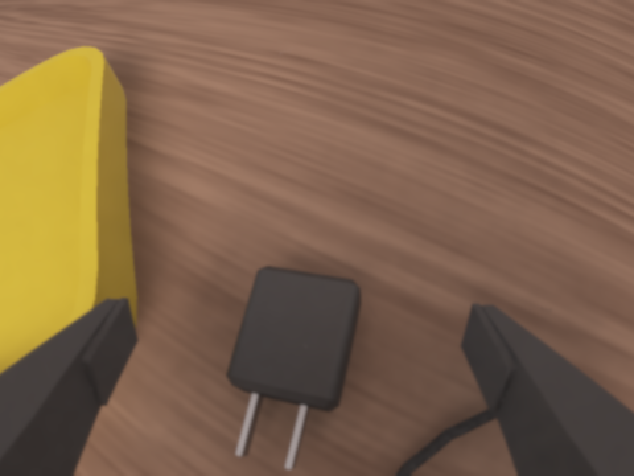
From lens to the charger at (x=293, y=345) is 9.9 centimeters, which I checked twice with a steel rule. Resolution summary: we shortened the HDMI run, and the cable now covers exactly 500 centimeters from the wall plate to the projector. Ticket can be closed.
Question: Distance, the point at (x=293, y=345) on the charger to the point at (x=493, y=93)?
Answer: approx. 13 centimeters

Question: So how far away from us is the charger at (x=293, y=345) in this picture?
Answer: 9.9 centimeters

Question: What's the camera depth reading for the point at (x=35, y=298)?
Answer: approx. 13 centimeters

